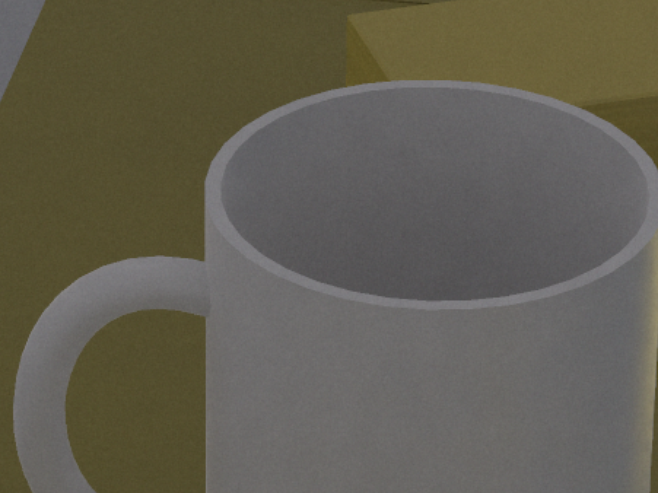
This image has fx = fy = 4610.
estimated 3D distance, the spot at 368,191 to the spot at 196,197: 15.4 cm
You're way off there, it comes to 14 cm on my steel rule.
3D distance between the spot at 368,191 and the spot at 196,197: 14 cm
